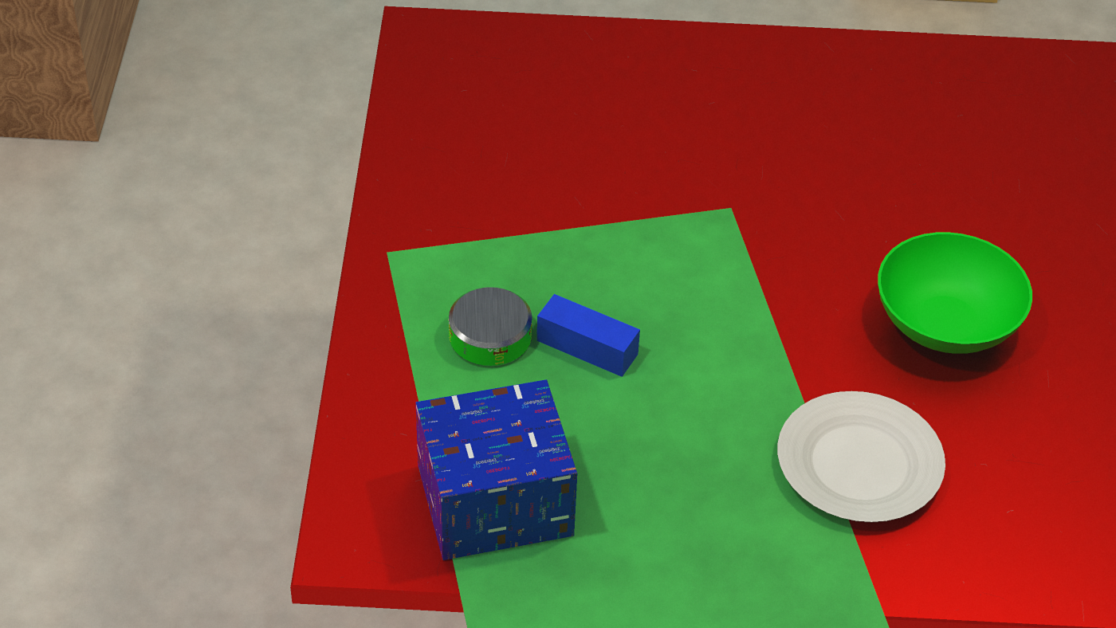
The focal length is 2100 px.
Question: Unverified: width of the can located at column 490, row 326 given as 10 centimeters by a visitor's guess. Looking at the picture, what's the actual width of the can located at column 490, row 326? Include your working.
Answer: Depth ≈ 212.3 cm
Endpoints: (449, 326), (531, 326)
Span in the image = 531 − 449 = 82 px
Actual span = depth × span in the image / focal length = 212.3 × 82 / 2100 = 8.3 cm
